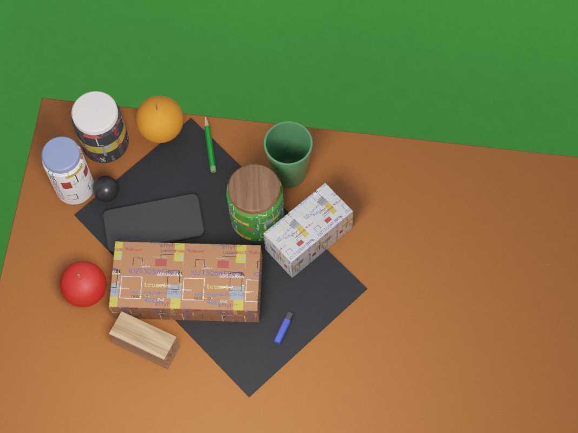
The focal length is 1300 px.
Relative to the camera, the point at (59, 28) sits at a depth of 9.7 feet.
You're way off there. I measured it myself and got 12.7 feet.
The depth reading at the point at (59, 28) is 12.7 feet.
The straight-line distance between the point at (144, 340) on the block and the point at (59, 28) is 5.2 feet.
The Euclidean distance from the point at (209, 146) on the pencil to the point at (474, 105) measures 3.9 feet.
